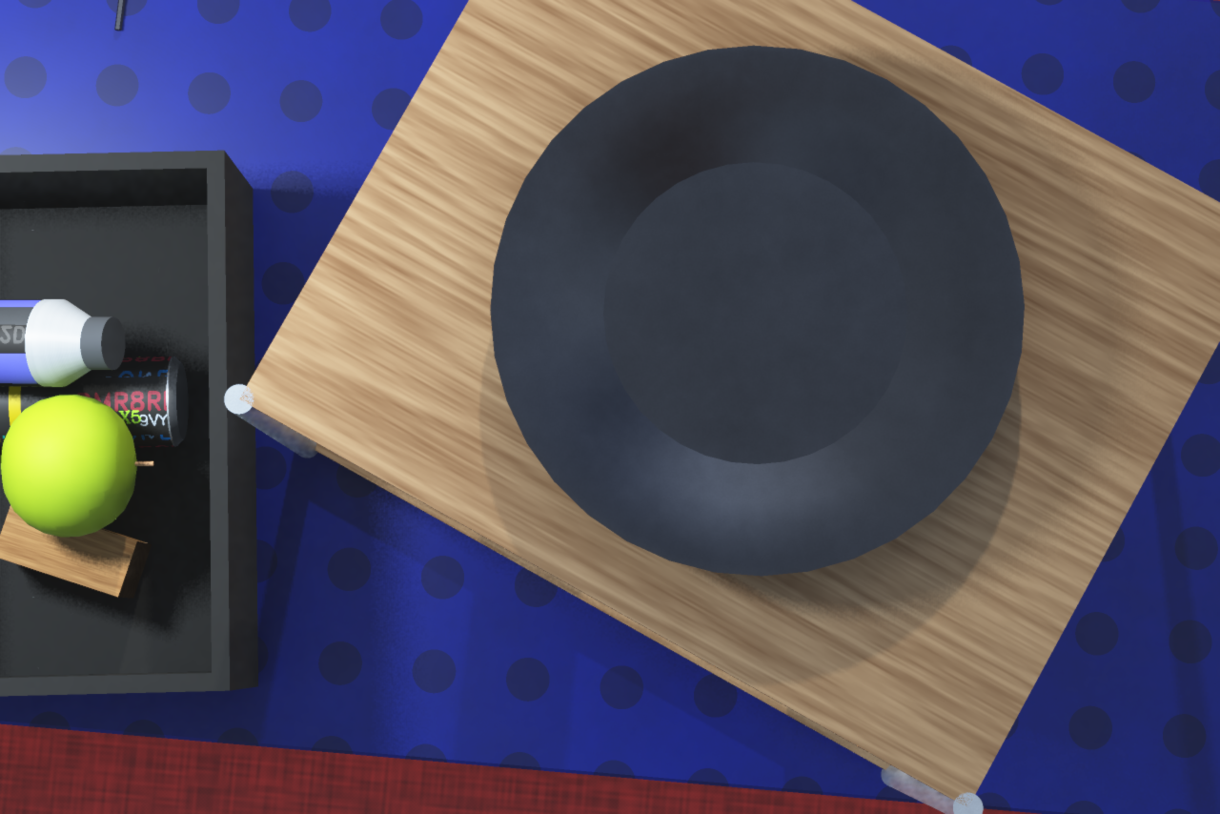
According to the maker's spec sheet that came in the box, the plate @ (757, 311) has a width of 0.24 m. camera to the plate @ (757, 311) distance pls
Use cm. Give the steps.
Real size ≈ 24.0 cm (given)
Edge pixels: (566, 125), (947, 495)
Size in the image = √((947 − 566)² + (495 − 125)²) = 531 px
Focal length ≈ 2520 px
Distance from the camera = focal length × real size ÷ size in the image = 2520 × 24.0 ÷ 531 = 113.9 cm
